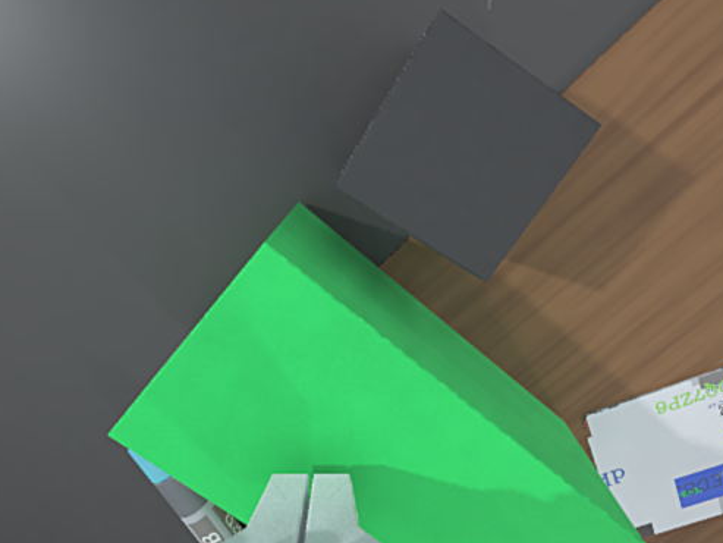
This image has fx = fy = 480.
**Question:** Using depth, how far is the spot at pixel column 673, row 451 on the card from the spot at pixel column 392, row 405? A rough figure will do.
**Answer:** Approximately 0.11 metres.

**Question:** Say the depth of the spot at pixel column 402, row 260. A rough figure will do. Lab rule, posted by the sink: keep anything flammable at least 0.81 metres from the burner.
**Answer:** Approximately 0.13 metres.

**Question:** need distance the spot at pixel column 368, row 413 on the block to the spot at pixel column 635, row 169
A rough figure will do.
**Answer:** Approximately 0.1 metres.

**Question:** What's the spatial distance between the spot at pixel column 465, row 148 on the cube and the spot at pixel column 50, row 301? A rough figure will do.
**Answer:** Approximately 0.13 metres.

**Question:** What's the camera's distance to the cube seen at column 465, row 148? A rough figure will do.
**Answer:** Approximately 0.09 metres.

